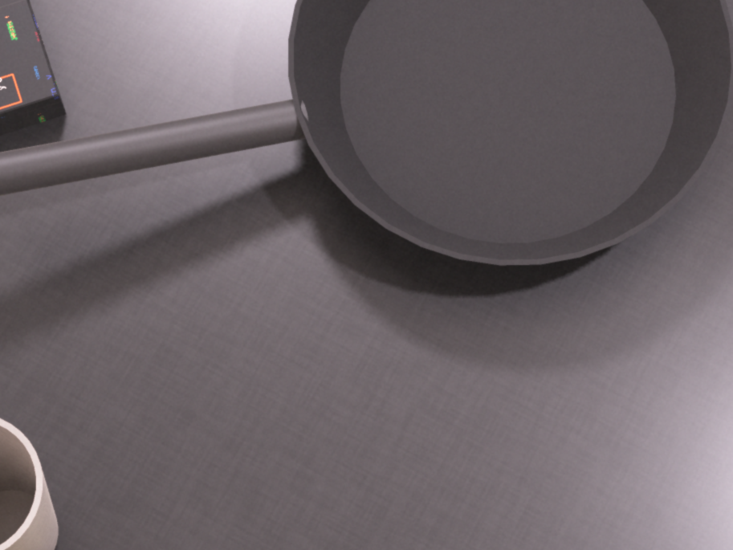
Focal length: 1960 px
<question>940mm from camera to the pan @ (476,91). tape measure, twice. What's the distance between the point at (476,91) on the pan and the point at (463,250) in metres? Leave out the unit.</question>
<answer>0.095</answer>
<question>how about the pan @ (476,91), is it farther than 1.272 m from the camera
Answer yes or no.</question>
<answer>No</answer>
